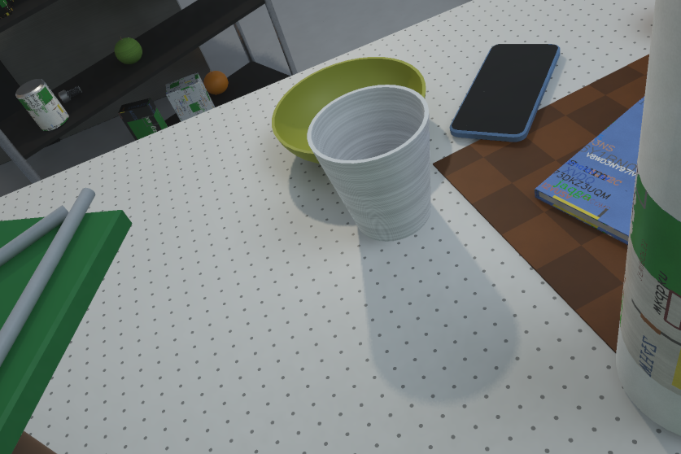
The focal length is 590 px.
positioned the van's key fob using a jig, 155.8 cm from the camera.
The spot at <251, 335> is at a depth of 44 cm.
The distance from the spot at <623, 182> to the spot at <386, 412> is 23.9 cm.
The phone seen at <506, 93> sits 54.2 cm from the camera.
